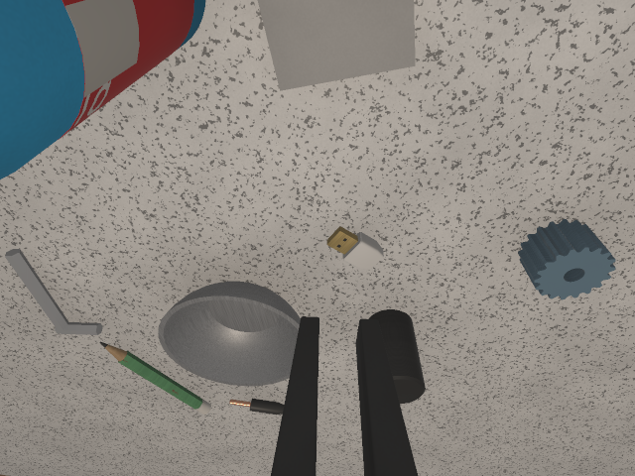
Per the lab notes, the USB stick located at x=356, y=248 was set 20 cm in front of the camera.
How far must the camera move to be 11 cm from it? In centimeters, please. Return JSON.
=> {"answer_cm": 9}
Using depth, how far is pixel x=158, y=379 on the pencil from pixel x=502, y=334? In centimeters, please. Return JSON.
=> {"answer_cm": 26.3}
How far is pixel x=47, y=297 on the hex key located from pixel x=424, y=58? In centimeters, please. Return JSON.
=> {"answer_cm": 26.3}
